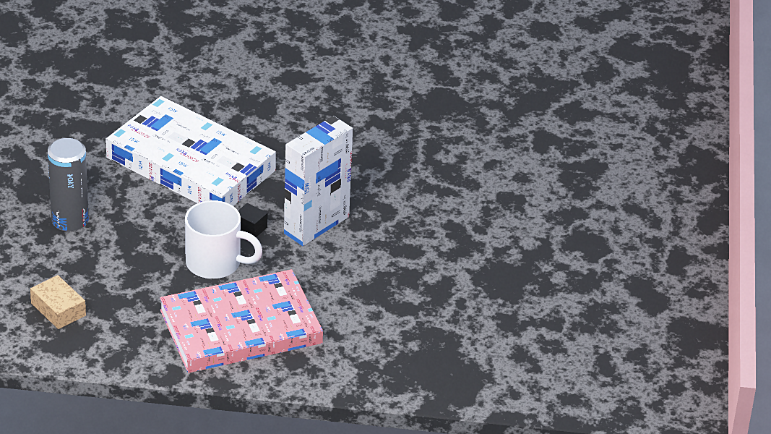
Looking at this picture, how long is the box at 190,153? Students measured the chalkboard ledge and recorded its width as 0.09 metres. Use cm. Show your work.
Distance from the camera ≈ 381.2 cm
Endpoints: (125, 123), (255, 186)
Span in pixels = sqrt((255 - 125)^2 + (186 - 123)^2) = 144 px
Focal length ≈ 2620 px
Real span = distance from the camera * span in pixels / focal length = 381.2 * 144 / 2620 = 21.0 cm
